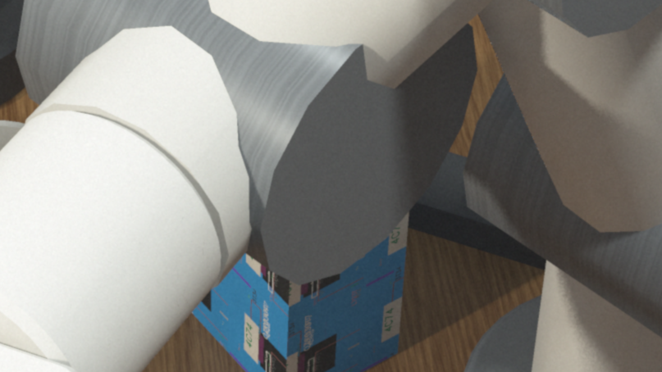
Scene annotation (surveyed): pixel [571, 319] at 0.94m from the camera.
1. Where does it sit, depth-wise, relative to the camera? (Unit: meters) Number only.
0.94
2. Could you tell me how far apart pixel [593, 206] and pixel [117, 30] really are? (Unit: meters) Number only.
0.177
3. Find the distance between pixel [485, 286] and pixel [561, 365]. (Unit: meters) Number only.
0.122
